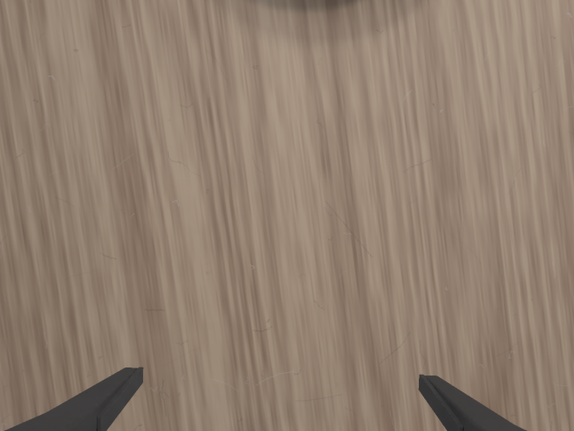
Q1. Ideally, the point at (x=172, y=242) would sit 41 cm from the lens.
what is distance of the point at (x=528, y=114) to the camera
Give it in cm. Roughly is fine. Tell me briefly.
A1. About 23 cm.

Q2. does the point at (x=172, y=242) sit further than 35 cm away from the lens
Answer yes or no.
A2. no

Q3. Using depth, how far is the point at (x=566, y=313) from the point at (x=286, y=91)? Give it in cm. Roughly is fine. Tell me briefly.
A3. Roughly 19 cm.

